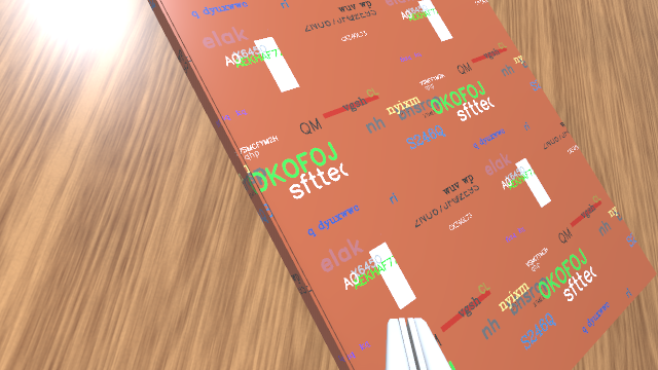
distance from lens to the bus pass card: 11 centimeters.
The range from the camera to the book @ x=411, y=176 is 17 centimeters.
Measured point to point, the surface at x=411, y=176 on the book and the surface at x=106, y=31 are 12.4 centimeters apart.
